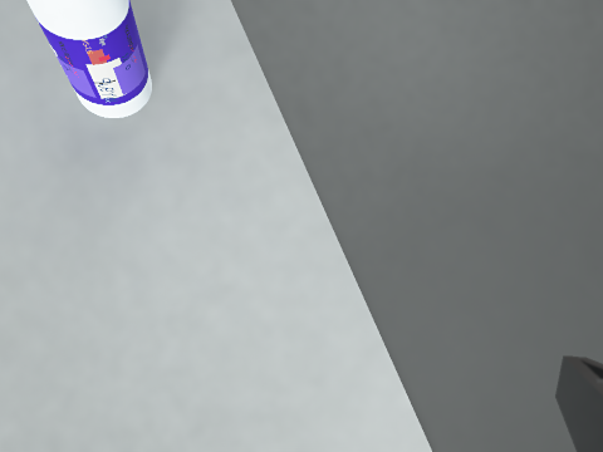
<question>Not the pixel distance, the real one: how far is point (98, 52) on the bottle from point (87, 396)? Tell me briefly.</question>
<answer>0.18 m</answer>
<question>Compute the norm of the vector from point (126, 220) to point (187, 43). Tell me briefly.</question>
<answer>Around 0.13 m, point to point.</answer>
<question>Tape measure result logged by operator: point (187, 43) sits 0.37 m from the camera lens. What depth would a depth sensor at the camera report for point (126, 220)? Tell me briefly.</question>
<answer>Depth: 0.33 m.</answer>
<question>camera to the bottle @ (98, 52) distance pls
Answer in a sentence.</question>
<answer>The depth is 0.28 m.</answer>
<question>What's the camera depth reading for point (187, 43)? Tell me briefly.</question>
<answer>Using the given value, 0.37 m.</answer>
